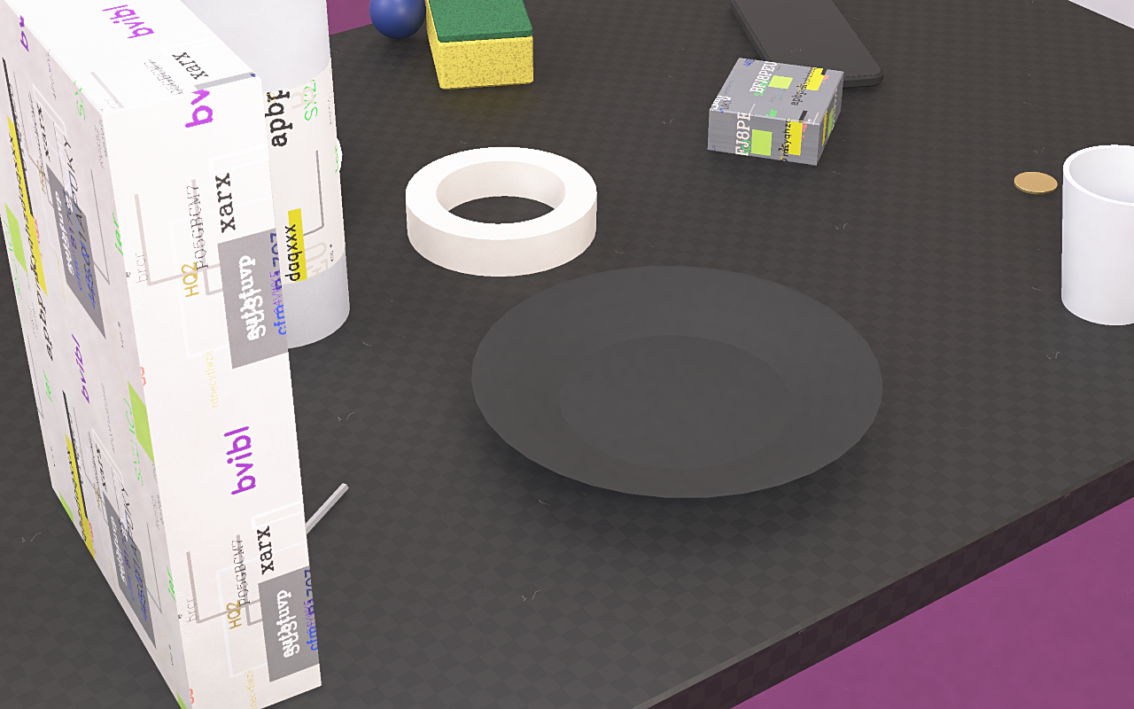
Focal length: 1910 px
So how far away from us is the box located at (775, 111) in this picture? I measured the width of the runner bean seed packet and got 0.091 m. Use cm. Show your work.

Physical span ≈ 8.1 cm
Edges: (713, 103), (837, 119)
Span in pixels = √((837 - 713)² + (119 - 103)²) = 125 px
Depth = focal length · physical span / span in pixels = 1910 · 8.1 / 125 = 123.8 cm
